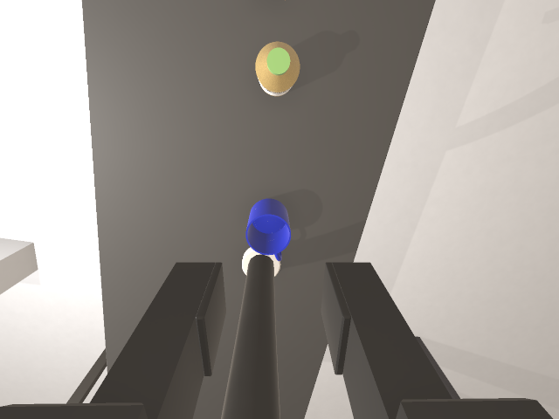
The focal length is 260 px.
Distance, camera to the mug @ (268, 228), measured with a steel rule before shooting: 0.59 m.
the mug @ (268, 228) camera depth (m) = 0.59
